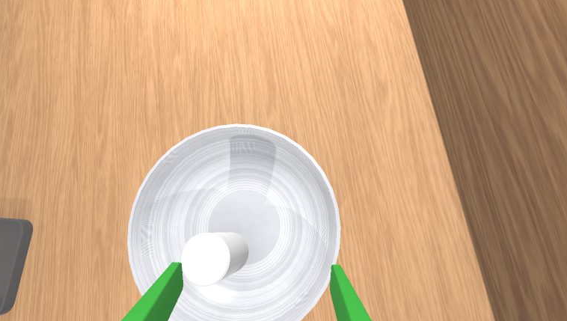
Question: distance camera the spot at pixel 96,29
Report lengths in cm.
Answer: 37.2 cm

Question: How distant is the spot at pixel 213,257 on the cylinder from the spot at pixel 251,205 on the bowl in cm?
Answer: 8.7 cm

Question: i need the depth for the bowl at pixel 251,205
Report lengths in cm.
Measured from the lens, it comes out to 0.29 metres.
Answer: 29 cm

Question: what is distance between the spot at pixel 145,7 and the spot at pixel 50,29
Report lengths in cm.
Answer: 13.9 cm

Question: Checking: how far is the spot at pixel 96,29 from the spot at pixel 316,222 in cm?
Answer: 38.7 cm

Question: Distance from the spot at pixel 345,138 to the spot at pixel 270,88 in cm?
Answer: 10.7 cm

